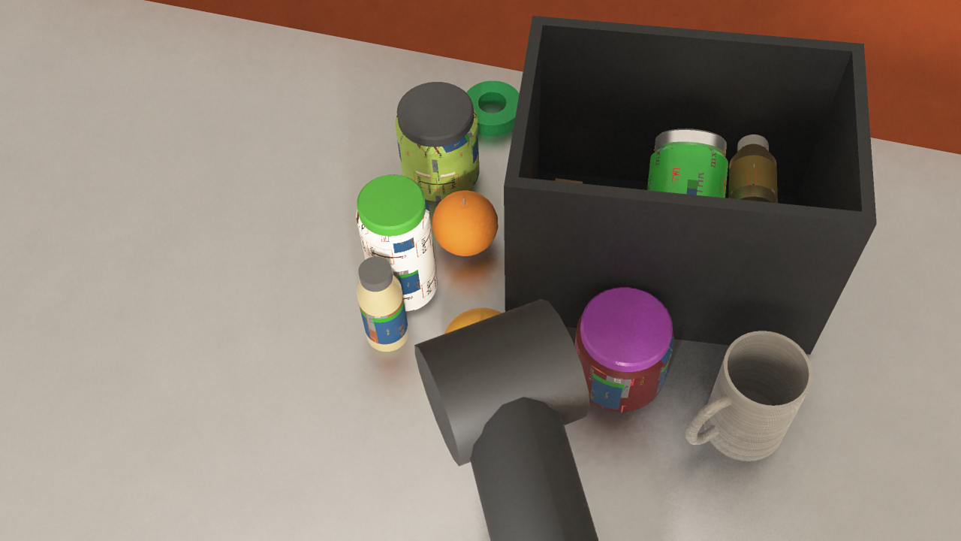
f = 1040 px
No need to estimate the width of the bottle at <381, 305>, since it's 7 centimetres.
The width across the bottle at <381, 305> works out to 7 centimetres.
